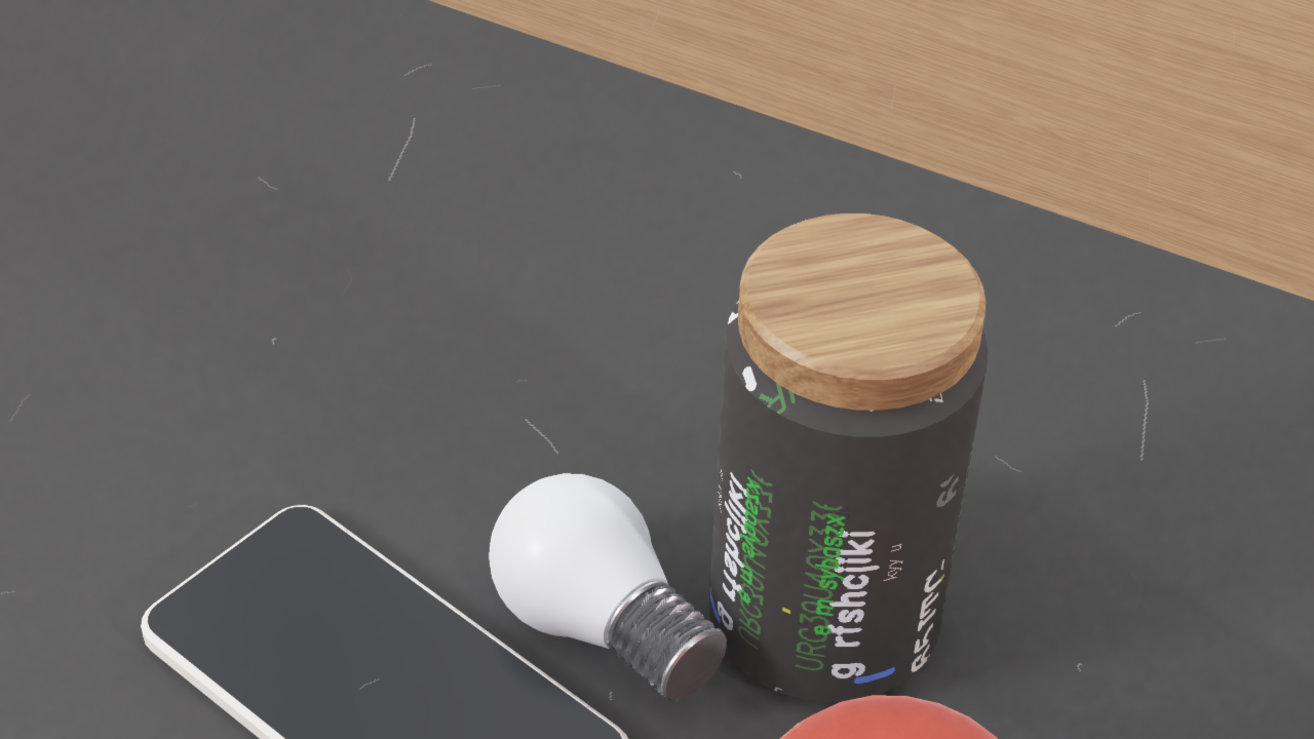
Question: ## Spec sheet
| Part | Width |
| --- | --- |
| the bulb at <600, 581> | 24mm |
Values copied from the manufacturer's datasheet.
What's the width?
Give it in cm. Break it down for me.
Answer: True span ≈ 2.4 cm, as given
So the width is 2.4 cm.
